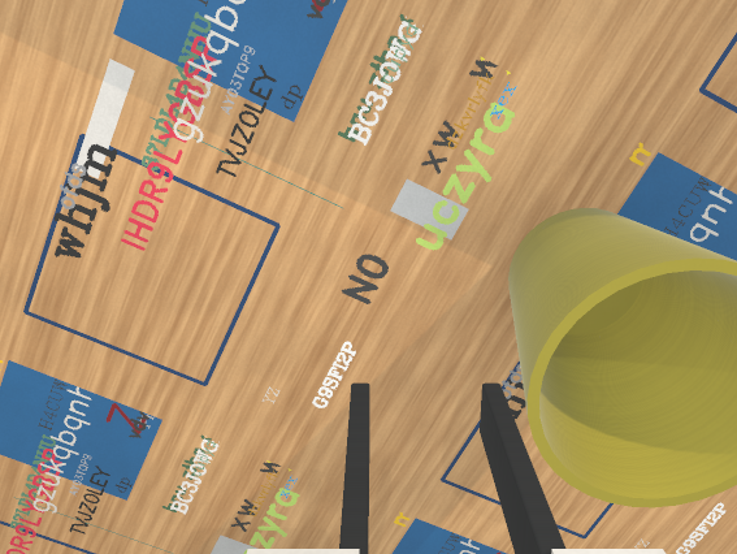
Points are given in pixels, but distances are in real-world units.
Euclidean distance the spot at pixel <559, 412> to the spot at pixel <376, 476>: 10 centimetres
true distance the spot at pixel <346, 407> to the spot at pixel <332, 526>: 6 centimetres
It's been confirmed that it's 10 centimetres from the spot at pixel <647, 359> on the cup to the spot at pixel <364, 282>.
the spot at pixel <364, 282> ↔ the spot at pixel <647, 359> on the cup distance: 10 centimetres
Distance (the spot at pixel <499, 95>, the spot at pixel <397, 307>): 8 centimetres
